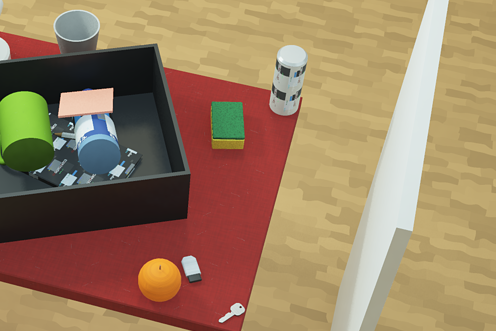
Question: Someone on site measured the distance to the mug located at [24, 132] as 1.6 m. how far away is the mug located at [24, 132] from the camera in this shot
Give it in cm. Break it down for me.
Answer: Depth ≈ 160.0 cm (from the question)
So the depth is 160.0 cm.
